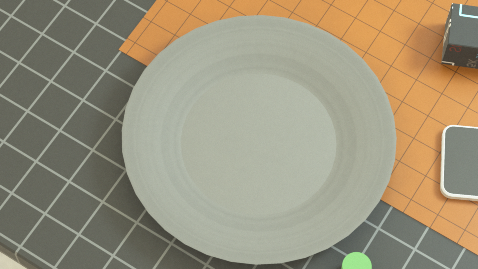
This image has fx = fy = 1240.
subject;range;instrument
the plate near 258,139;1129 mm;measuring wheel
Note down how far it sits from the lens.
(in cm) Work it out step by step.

Depth = 112.9 cm (your figure)
No estimate is needed, so the answer is 112.9 cm.
